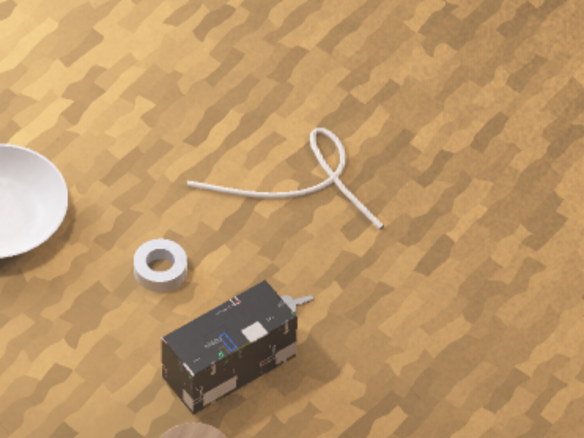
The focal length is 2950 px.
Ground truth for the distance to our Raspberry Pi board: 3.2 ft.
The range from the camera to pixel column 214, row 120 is 11 ft.
